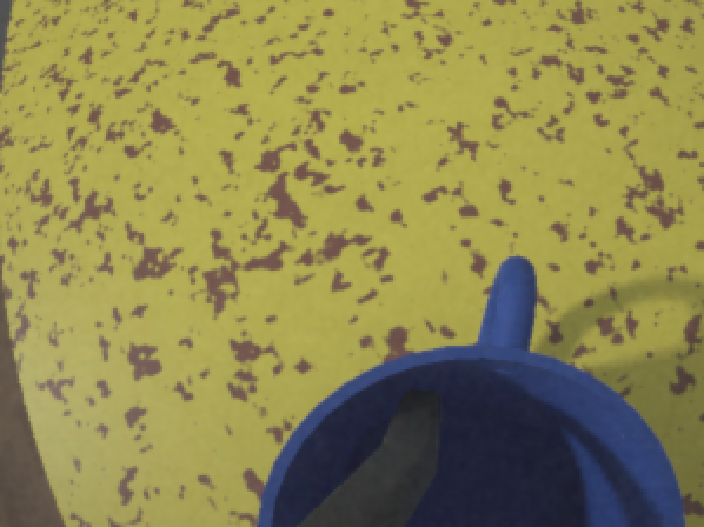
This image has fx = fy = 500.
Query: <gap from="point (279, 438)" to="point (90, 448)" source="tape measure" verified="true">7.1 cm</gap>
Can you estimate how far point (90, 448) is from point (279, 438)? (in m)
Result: 0.071 m
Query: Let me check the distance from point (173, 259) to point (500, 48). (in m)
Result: 0.164 m
